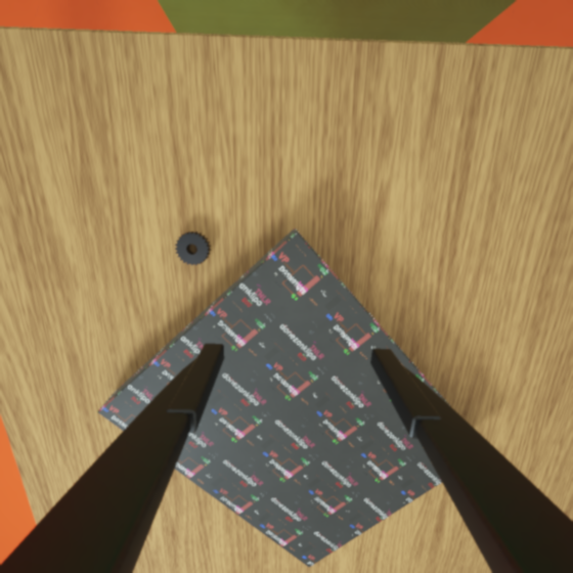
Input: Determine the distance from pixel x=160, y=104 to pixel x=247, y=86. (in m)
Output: ~0.051 m
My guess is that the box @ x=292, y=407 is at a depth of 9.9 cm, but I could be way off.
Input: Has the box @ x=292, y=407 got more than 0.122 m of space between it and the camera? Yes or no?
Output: Yes
